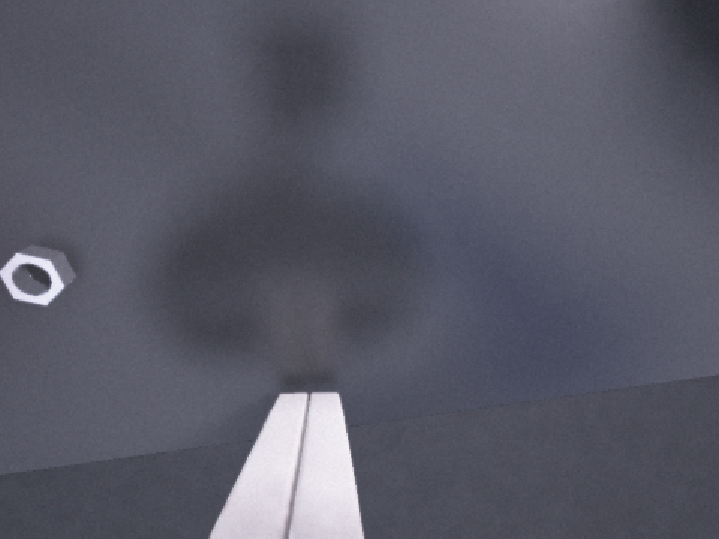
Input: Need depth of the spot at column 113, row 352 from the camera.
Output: ~9.7 cm
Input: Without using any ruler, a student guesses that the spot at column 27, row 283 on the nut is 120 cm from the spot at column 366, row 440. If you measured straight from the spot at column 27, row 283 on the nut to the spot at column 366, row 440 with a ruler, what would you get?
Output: ~111.5 cm
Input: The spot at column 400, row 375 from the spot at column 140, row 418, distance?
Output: ~6.2 cm
